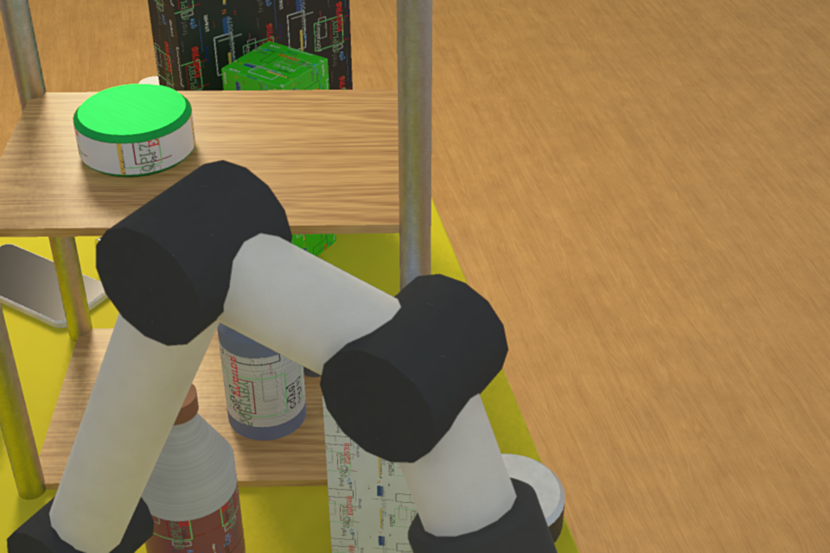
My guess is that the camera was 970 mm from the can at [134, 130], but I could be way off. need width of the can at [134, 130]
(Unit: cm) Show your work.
Depth ≈ 89.4 cm
Edge pixels: (76, 137), (193, 123)
Size in pixels = √((193 - 76)² + (137 - 123)²) = 118 px
Focal length ≈ 1250 px
Physical size = depth · size in pixels / focal length = 89.4 · 118 / 1250 = 8.4 cm
